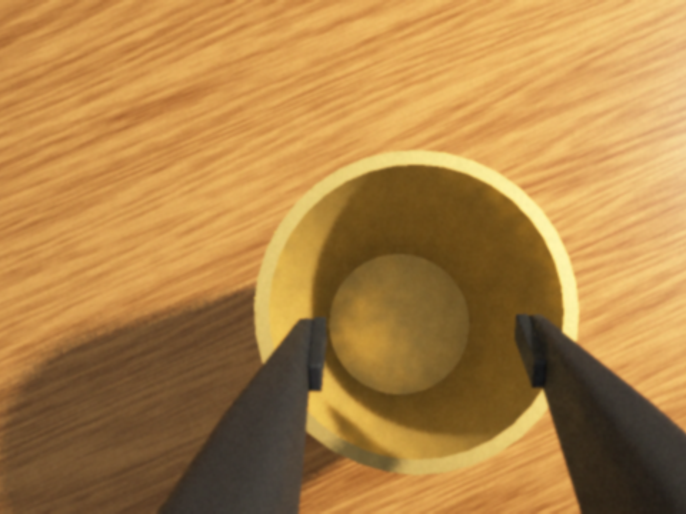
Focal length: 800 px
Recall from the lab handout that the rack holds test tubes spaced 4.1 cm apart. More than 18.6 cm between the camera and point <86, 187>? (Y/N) Y
